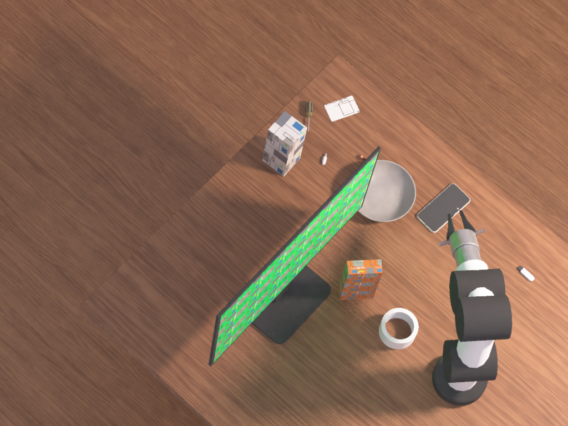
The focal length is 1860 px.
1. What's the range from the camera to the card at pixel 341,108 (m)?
around 5.15 m
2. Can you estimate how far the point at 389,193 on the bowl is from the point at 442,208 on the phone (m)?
around 0.15 m
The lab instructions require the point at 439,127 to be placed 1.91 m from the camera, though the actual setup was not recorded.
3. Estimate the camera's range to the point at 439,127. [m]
around 6.03 m
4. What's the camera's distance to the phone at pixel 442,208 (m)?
around 5.05 m
